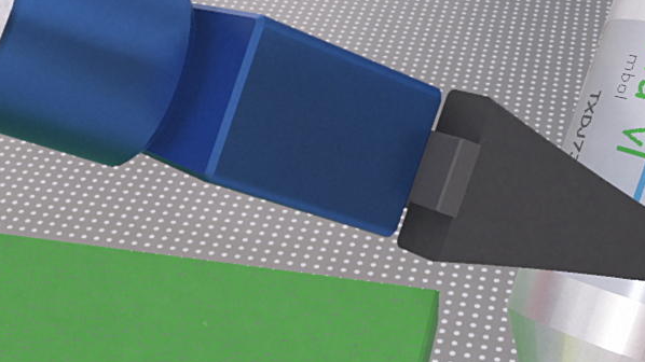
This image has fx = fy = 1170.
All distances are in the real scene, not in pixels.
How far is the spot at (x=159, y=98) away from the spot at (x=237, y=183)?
I'd say 26 mm.

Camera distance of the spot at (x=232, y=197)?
2074 mm or so.

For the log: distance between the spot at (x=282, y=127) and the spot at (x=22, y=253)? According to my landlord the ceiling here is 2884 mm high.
~503 mm

